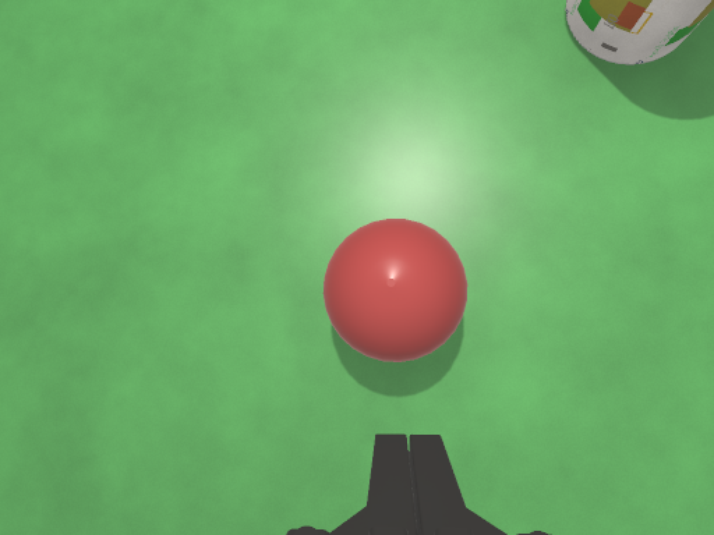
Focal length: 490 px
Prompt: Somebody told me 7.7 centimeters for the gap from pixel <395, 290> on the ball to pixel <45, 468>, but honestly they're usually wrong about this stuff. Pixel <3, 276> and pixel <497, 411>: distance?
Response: Roughly 29.2 centimeters

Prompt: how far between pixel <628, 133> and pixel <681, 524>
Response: Roughly 19.5 centimeters

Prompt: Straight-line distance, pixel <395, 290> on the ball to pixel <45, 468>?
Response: Roughly 22.8 centimeters

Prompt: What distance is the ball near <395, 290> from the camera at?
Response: Roughly 19.6 centimeters

